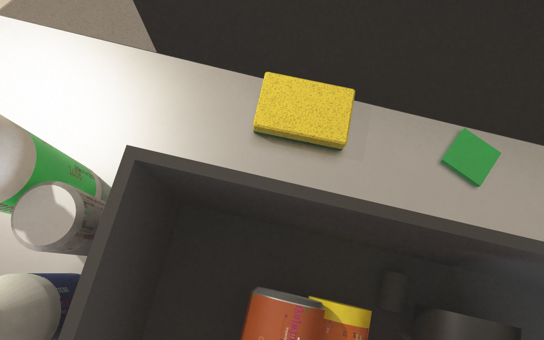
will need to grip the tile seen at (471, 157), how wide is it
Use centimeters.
5.2 centimetres or so.
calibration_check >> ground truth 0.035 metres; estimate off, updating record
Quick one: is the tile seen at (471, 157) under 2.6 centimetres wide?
no
